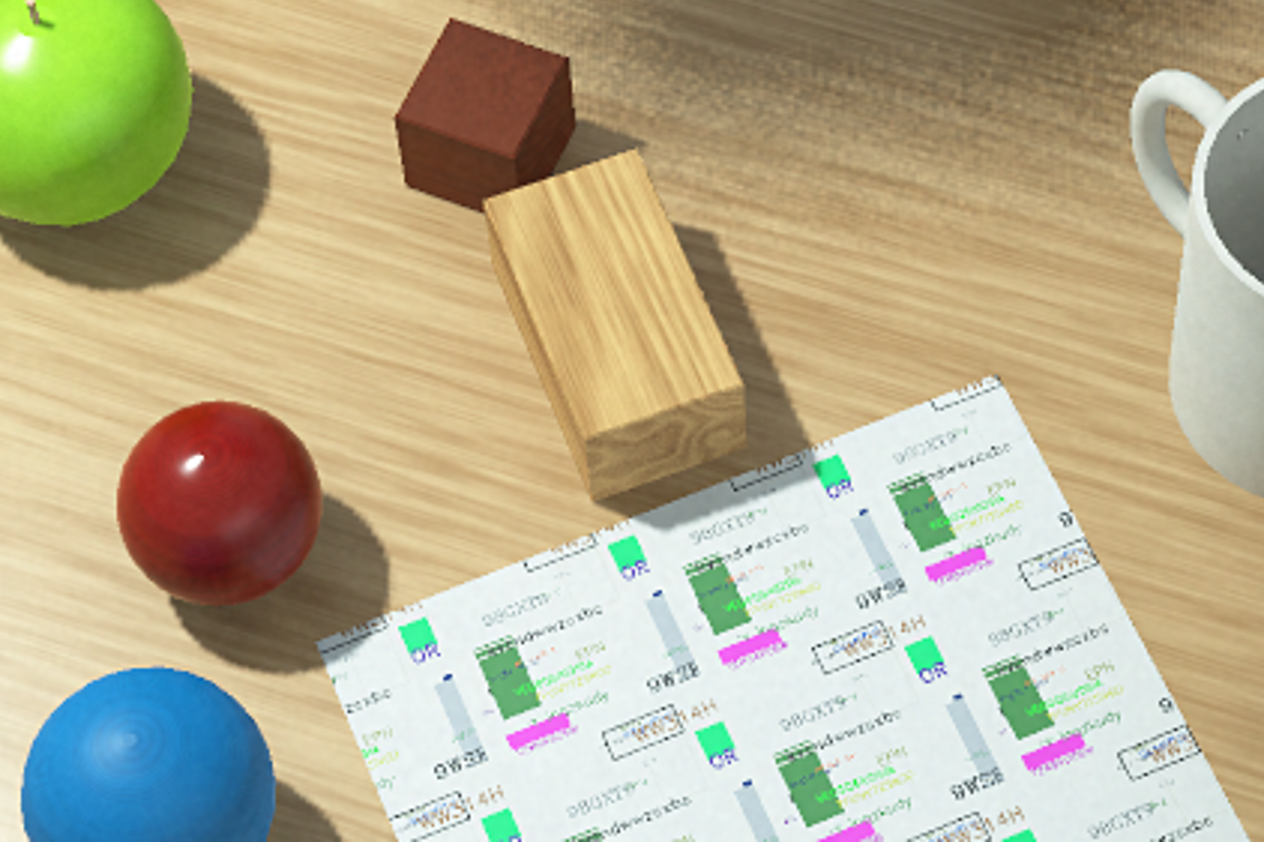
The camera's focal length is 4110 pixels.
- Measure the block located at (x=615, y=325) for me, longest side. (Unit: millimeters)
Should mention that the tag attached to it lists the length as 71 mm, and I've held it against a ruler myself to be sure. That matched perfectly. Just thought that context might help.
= 71
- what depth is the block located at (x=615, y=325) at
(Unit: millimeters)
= 903
